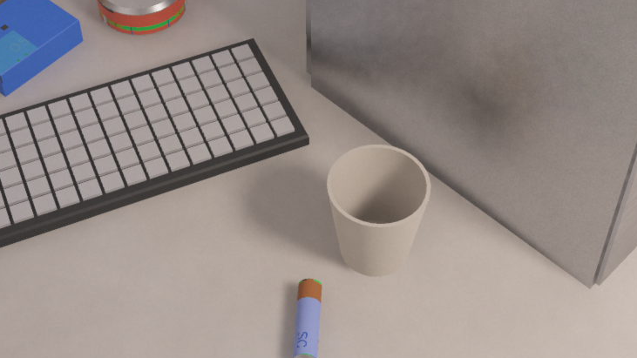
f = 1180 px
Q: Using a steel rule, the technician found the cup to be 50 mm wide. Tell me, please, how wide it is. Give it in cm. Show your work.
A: Real size ≈ 5.0 cm (from the question)
Answer: 5.0 cm
